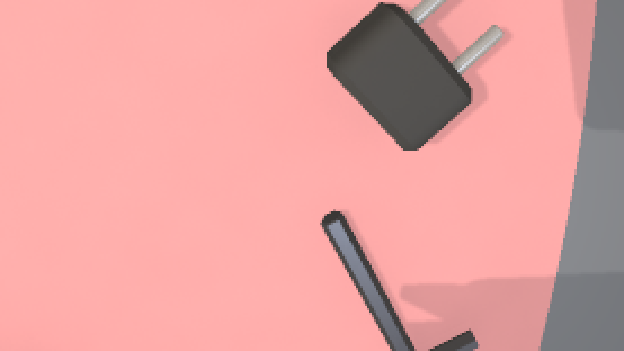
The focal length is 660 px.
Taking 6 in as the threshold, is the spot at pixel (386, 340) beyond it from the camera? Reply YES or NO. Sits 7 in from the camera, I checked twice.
YES.

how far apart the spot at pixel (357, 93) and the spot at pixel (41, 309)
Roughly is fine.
~4 in.

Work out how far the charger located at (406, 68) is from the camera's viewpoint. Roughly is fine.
~5 in.

